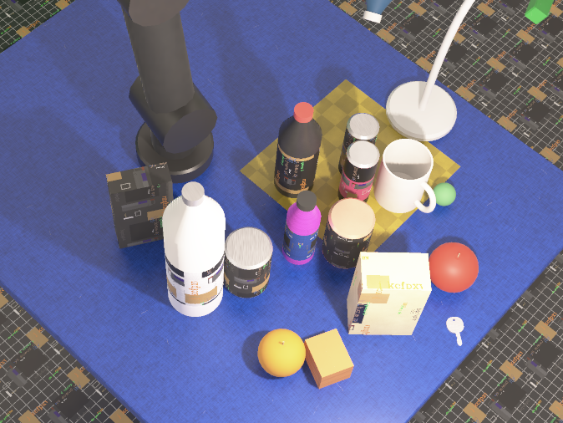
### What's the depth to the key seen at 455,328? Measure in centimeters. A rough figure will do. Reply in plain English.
I'd estimate 160 centimetres.

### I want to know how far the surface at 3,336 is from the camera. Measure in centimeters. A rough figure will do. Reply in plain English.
About 253 centimetres.

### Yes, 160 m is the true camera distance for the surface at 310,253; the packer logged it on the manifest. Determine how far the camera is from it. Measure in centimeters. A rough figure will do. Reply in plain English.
About 162 centimetres, going by the photo. Is 160 m a typo?

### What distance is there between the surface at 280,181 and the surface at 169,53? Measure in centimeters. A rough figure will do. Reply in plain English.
Around 34 centimetres, point to point.

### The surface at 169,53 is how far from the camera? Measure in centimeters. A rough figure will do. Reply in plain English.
It's roughly 144 centimetres from the lens.

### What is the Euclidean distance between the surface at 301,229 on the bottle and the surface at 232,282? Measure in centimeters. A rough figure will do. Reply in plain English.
~14 centimetres

